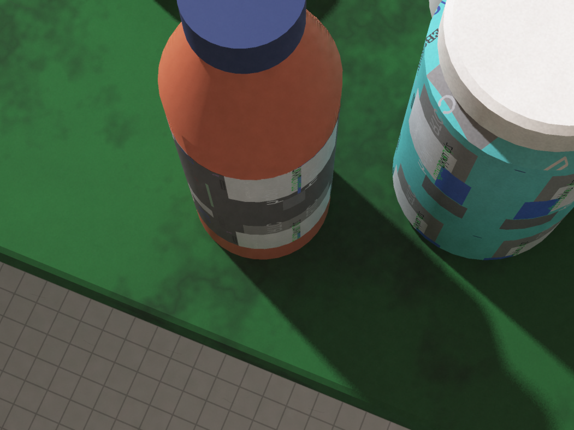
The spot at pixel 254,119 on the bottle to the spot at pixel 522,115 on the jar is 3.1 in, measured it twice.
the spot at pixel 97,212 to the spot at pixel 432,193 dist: 5.9 in
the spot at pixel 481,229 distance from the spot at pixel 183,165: 4.6 in
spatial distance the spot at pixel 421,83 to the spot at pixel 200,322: 5.8 in
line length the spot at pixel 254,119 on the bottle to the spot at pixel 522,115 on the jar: 3.1 in
